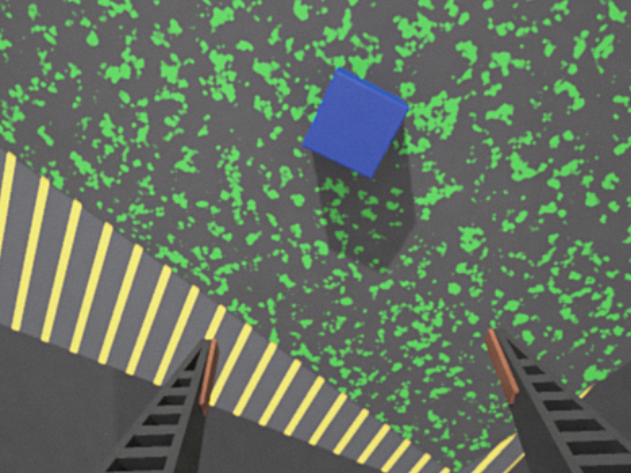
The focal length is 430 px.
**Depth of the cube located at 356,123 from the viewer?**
Roughly 20 cm.

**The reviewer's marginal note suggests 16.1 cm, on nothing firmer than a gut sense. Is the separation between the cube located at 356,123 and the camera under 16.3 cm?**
Nope.

